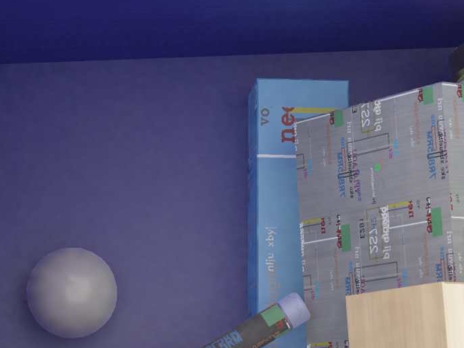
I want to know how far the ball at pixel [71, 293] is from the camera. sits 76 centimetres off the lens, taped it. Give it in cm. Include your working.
Depth ≈ 76.0 cm (your figure)
Answer: 76.0 cm
